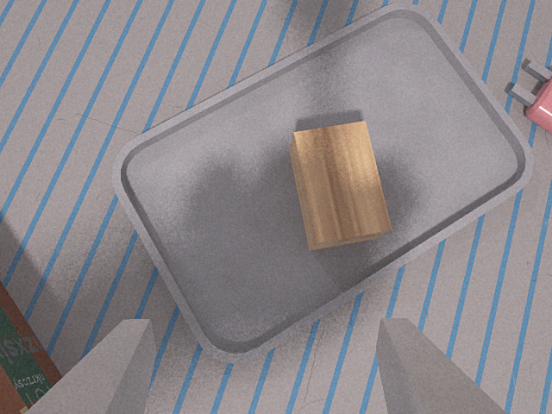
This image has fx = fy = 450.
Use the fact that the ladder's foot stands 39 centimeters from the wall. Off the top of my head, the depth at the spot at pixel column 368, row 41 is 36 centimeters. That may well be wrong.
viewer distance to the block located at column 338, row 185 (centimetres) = 24.2
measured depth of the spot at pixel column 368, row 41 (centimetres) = 29.9
